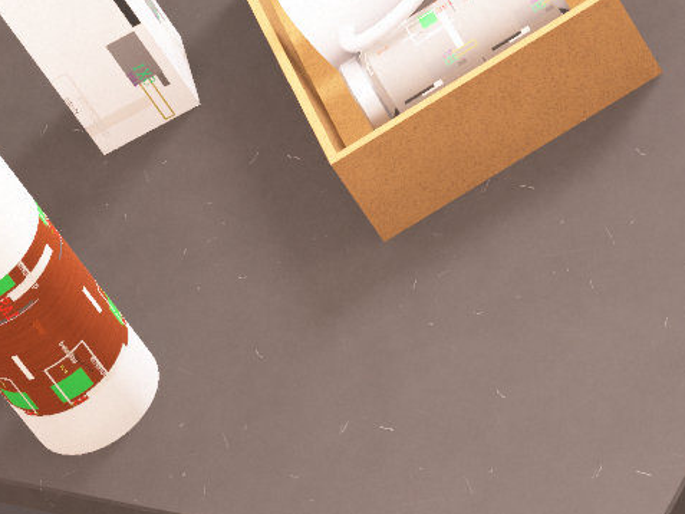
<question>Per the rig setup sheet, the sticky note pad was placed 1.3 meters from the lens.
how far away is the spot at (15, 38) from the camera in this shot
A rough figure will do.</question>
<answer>3 meters.</answer>
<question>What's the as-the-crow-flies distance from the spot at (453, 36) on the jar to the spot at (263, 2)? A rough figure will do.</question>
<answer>0.2 meters.</answer>
